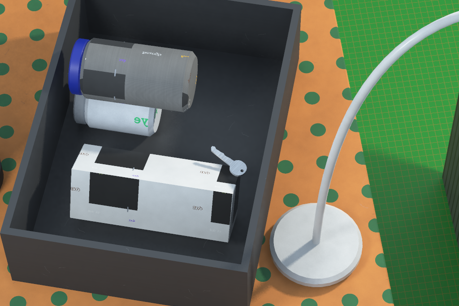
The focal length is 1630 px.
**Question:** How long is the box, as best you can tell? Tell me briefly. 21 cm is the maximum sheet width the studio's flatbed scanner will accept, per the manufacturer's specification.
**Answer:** 21 cm, roughly.

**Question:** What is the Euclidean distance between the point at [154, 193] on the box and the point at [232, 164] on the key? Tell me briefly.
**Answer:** Just about 11 cm.

